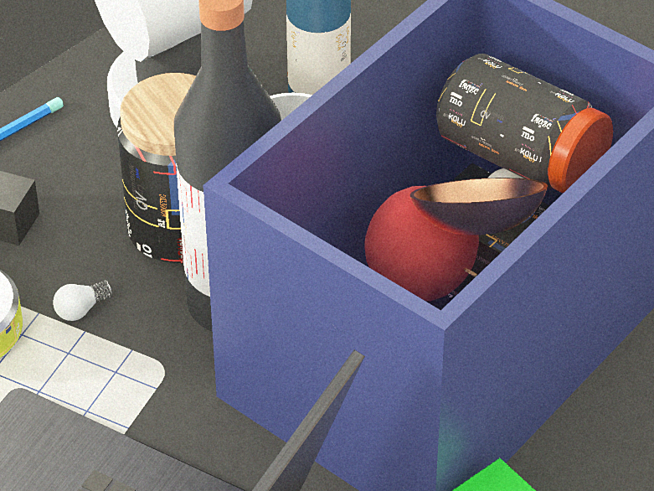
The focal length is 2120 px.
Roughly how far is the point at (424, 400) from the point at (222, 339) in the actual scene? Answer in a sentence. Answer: Measured point to point, the point at (424, 400) and the point at (222, 339) are 0.19 meters apart.
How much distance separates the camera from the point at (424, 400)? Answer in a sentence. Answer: The distance between the lens and the point at (424, 400) is 1.38 meters.
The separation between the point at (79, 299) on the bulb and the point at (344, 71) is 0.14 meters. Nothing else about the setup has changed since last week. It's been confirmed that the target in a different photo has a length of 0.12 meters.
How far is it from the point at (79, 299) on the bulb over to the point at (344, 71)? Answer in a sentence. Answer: Between the point at (79, 299) on the bulb and the point at (344, 71), the distance is 0.14 meters.
